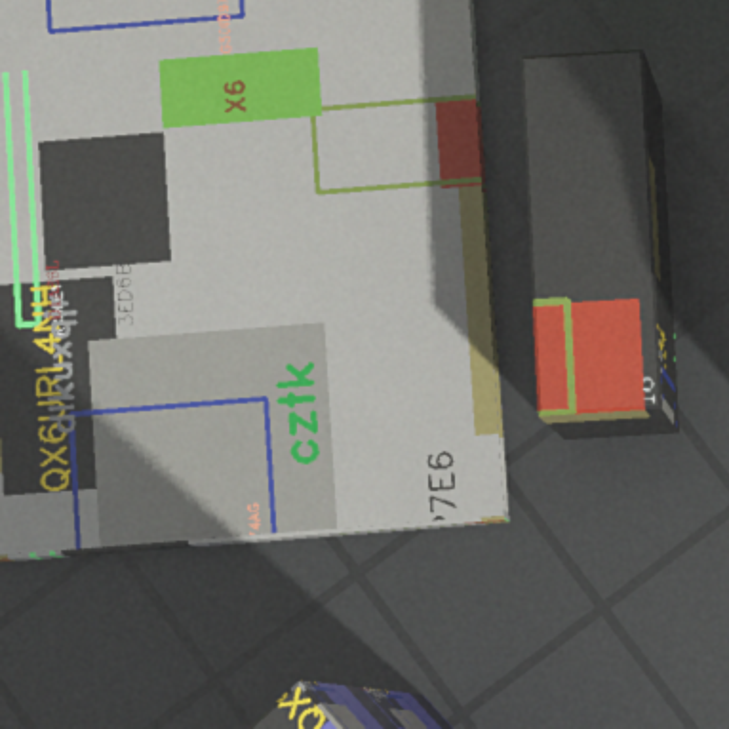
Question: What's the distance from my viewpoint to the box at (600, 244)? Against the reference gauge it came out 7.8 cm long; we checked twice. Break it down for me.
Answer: Real size: about 7.8 cm (as stated)
Endpoints: (589, 54), (609, 436)
Size in the image = sqrt((609 - 589)^2 + (436 - 54)^2) = 383 px
Focal length: about 4020 px
Depth = focal length * real size / size in the image = 4020 * 7.8 / 383 = 81.9 cm
